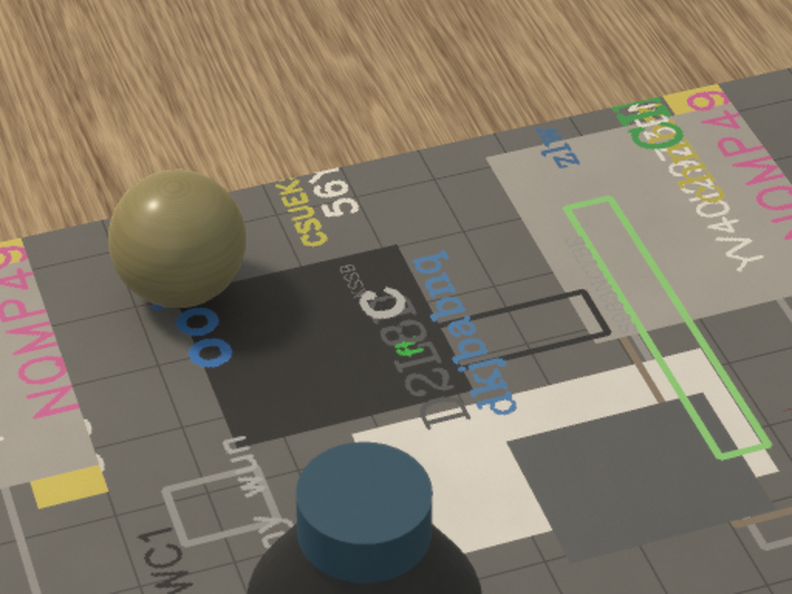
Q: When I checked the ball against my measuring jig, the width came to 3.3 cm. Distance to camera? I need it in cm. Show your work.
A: True span = 3.3 cm (your figure)
Opposite edges: (109, 238), (245, 238)
Span in the image = 245 - 109 = 136 px
Focal length ≈ 2320 px
Depth = focal length * true span / span in the image = 2320 * 3.3 / 136 = 56.3 cm
